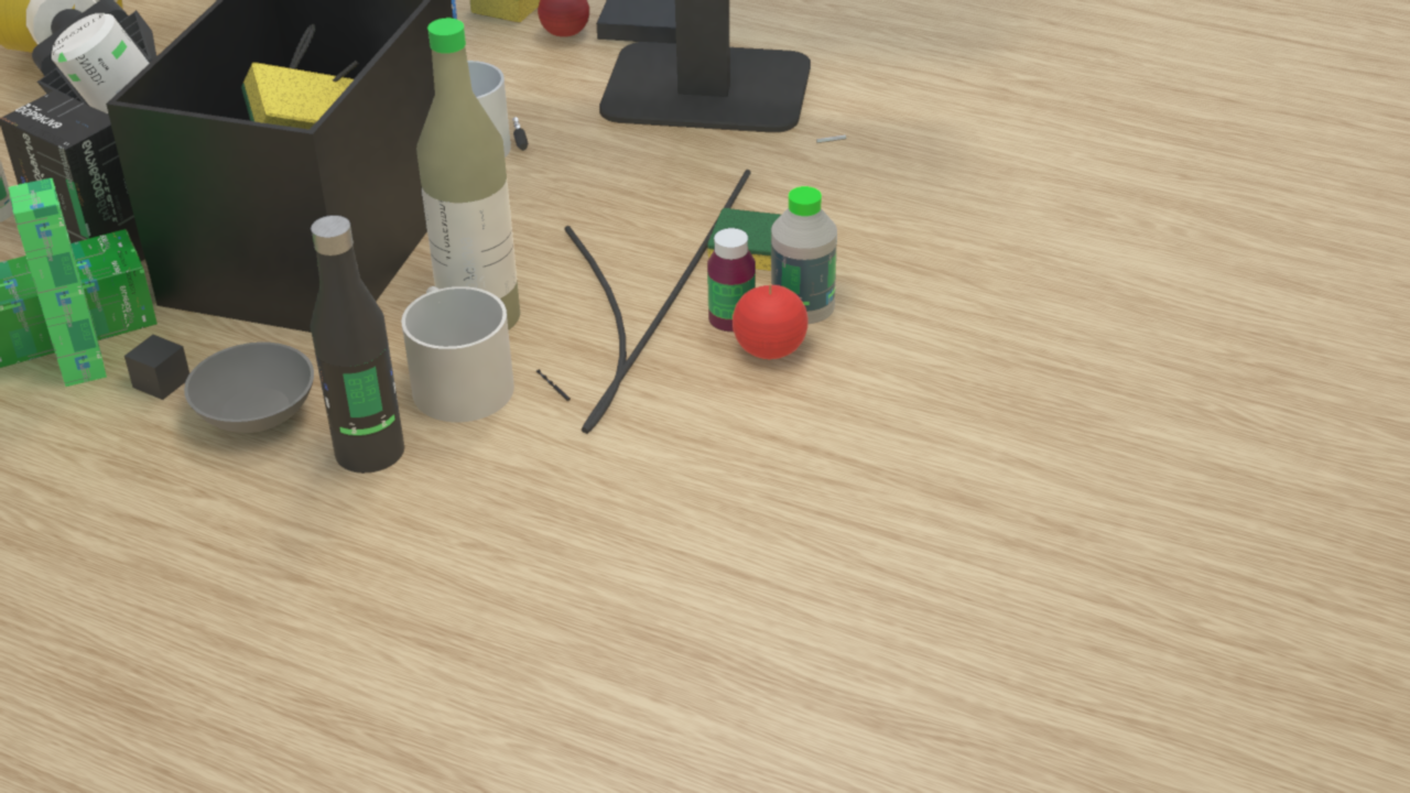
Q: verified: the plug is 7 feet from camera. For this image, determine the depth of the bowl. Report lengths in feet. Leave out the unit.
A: 6
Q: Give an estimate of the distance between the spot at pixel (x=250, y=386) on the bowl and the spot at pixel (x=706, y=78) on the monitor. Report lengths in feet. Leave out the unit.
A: 2
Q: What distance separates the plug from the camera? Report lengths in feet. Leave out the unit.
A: 7
